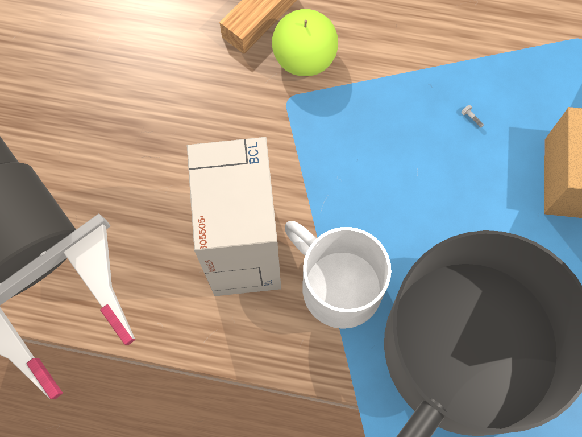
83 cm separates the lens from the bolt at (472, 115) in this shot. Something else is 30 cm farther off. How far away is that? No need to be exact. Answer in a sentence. That comes to 113 cm.
